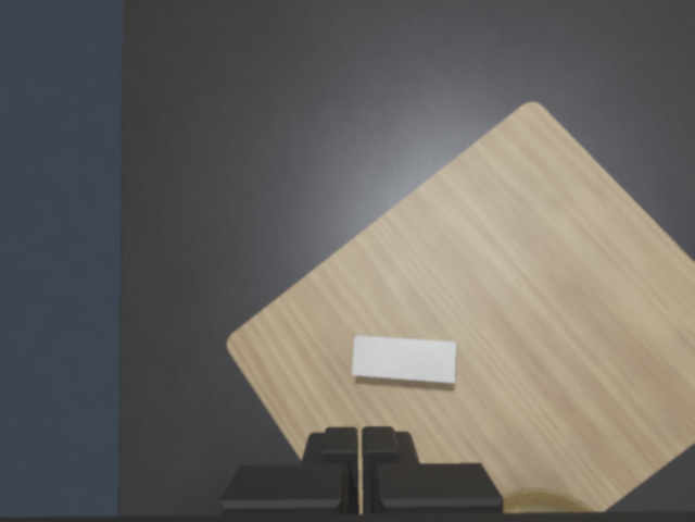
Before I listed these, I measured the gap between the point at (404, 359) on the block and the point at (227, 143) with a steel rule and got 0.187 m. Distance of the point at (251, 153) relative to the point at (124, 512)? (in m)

0.239

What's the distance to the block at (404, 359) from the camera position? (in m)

0.321

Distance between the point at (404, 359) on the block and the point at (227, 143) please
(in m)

0.187

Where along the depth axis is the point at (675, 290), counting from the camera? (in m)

0.317

